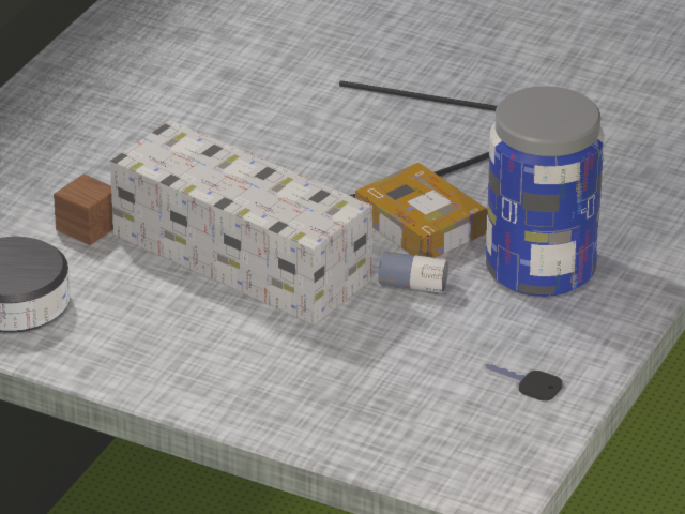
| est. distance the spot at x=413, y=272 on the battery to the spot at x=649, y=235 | 0.2 m |
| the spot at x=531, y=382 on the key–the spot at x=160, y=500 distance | 0.9 m |
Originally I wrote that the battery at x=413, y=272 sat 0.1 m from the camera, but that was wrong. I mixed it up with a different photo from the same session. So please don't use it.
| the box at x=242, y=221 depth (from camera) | 2.3 m |
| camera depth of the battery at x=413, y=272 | 2.3 m |
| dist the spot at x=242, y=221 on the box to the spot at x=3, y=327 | 0.2 m |
